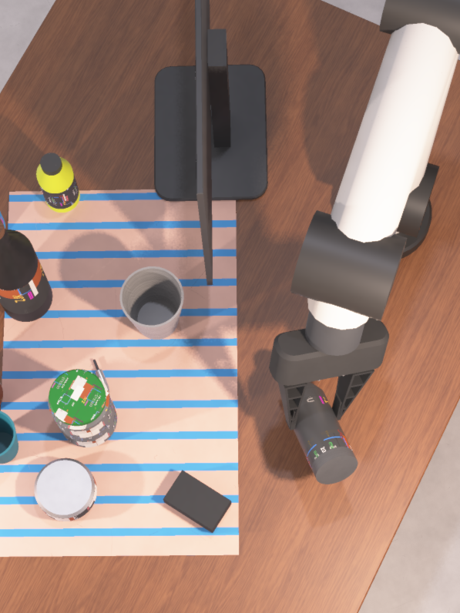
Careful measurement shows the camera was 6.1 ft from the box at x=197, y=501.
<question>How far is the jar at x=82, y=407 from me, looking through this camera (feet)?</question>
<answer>5.9 ft.</answer>
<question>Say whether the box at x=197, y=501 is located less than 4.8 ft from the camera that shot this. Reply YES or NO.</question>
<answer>NO.</answer>
